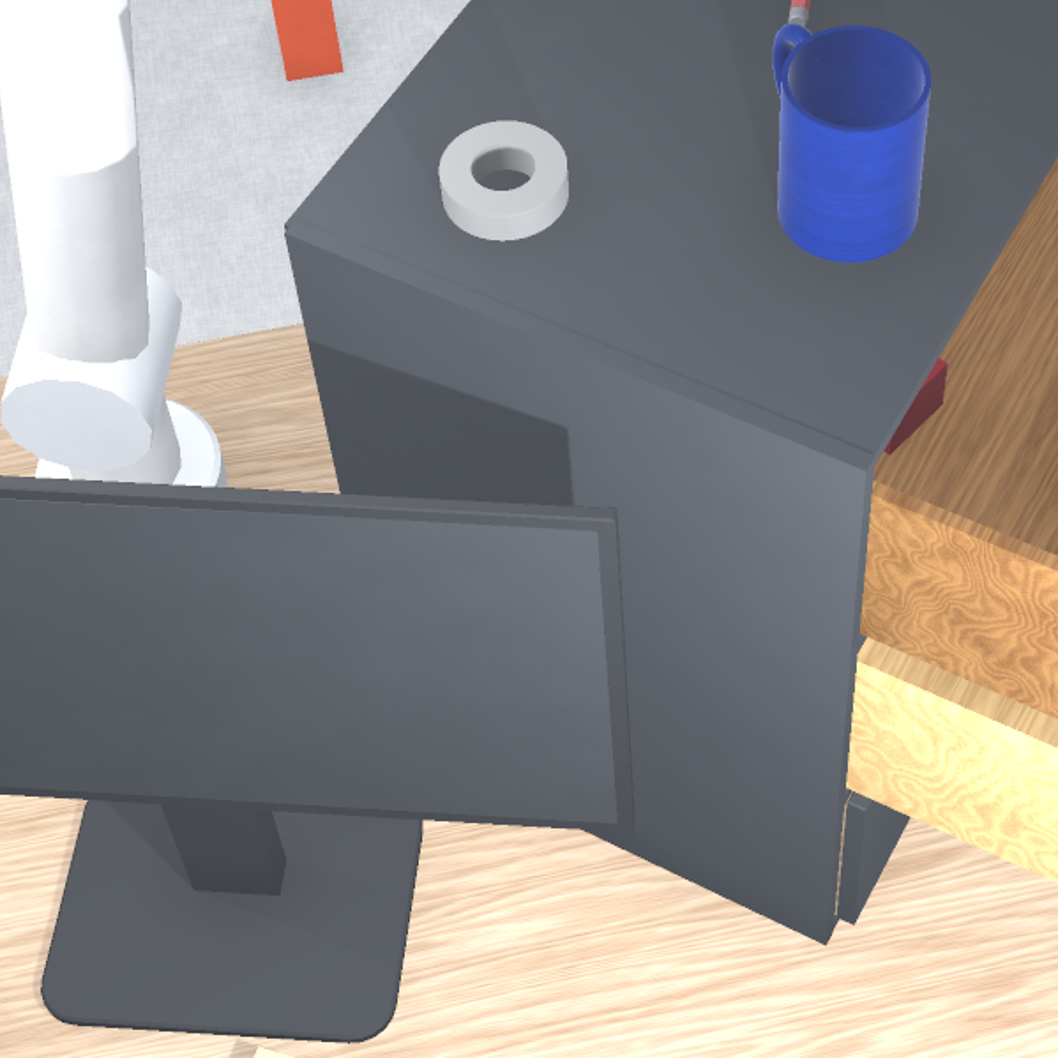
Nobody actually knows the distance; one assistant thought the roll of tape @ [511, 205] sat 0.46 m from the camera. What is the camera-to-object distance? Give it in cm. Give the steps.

Actual size ≈ 6.3 cm
Edges: (440, 180), (567, 180)
Size in pixels = 567 - 440 = 127 px
Focal length ≈ 2410 px
Distance from the camera = focal length × actual size / size in pixels = 2410 × 6.3 / 127 = 119.6 cm
